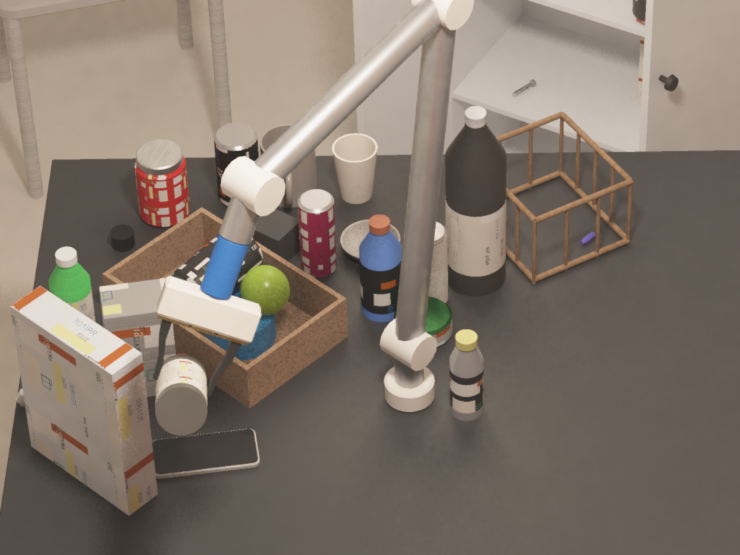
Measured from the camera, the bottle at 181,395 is 3.42 m away.
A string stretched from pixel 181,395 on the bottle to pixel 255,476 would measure 0.44 m.
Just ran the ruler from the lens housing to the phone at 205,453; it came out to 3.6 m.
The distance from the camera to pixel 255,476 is 3.58 m.
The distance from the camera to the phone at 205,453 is 3.6 m.
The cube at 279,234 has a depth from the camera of 3.85 m.
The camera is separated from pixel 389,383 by 3.65 m.
